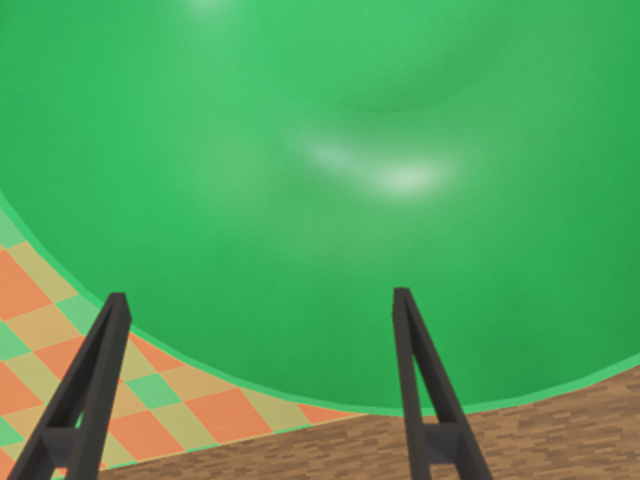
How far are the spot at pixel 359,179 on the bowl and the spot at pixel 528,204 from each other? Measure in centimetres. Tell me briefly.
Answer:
It's about 5 cm.
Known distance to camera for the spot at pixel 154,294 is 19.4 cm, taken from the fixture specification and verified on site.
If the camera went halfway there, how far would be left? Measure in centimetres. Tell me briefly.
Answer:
It works out to 9.7 cm.
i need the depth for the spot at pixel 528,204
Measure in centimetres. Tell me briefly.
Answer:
20.2 cm from the camera.
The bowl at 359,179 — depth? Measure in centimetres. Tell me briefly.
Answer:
Depth: 22 cm.
